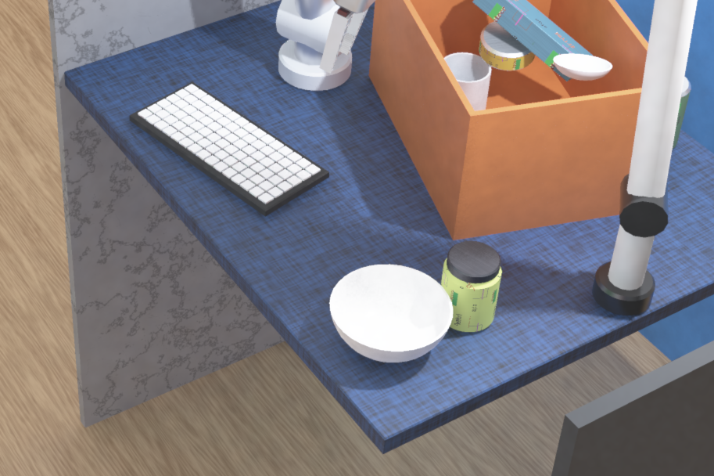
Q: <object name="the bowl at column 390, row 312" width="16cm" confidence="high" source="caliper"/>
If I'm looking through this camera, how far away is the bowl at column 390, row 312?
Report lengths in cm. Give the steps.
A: Physical size = 16.0 cm (from the question)
Endpoints: (331, 313), (452, 313)
Apparent size = 452 - 331 = 121 px
Focal length ≈ 1540 px
Depth = focal length · physical size / apparent size = 1540 · 16.0 / 121 = 203.6 cm
